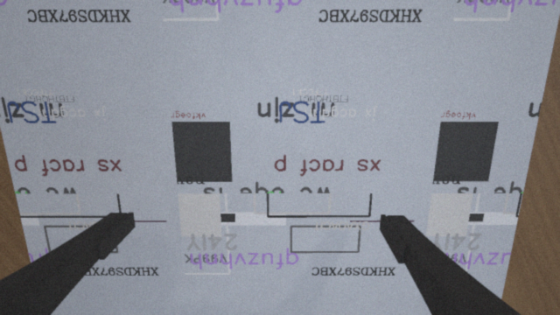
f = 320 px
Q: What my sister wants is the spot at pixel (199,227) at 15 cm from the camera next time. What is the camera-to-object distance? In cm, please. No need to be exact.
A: 14 cm
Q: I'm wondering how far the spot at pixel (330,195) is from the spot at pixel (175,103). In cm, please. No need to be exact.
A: 7 cm
